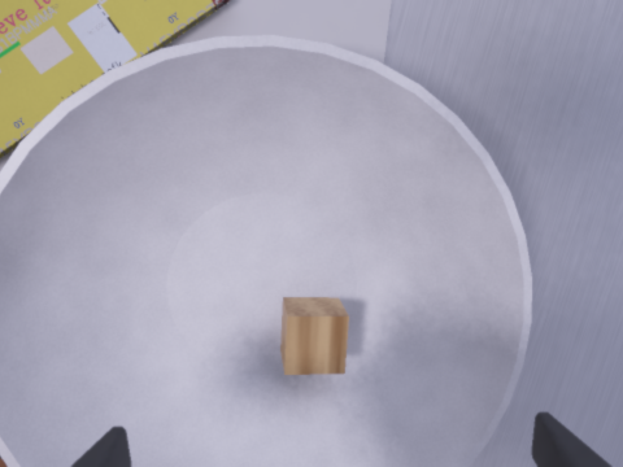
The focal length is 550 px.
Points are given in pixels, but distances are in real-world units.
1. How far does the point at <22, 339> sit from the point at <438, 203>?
14.7 centimetres or so.
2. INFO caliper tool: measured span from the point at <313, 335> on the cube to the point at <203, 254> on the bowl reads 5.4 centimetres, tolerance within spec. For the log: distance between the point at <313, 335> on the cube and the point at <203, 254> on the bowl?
Straight line: 5.4 centimetres.
